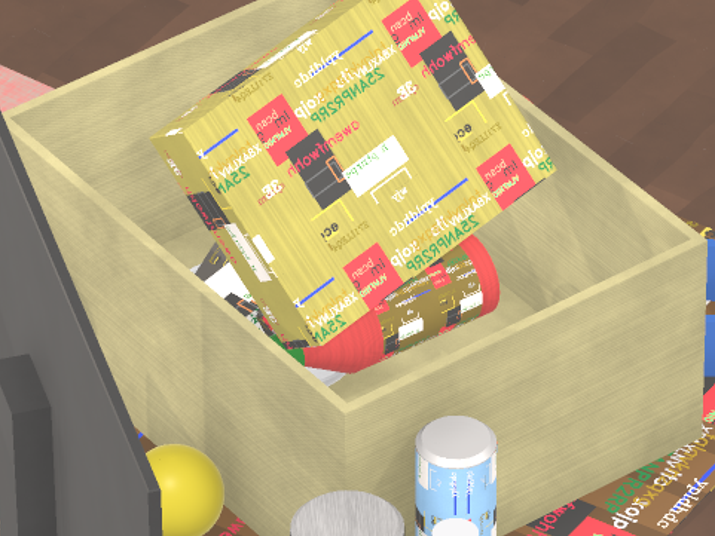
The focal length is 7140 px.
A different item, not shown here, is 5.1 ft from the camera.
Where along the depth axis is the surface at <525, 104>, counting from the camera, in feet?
15.9 ft

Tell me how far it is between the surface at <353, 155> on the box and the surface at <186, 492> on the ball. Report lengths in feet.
0.8 ft

